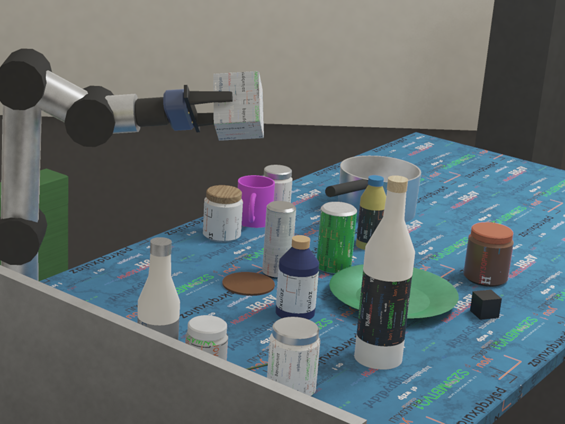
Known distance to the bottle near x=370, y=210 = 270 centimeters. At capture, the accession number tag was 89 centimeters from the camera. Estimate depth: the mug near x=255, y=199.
280 centimeters

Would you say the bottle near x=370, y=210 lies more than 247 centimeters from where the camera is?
Yep

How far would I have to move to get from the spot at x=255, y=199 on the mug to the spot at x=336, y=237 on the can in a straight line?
32 centimeters

